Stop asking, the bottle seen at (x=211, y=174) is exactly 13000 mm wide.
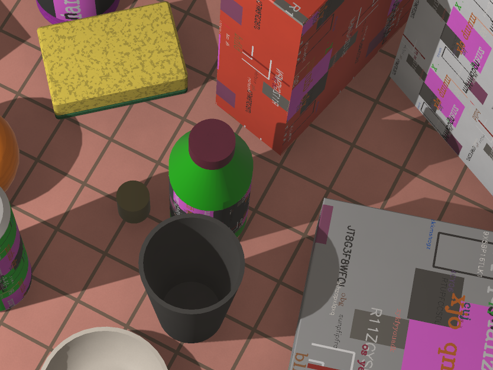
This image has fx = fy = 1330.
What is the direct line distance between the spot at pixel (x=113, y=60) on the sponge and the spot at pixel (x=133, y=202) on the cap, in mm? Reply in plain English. It comes to 112 mm.
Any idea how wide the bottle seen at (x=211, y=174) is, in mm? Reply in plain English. It looks closer to 55 mm, so I'd double-check that 13000 mm.
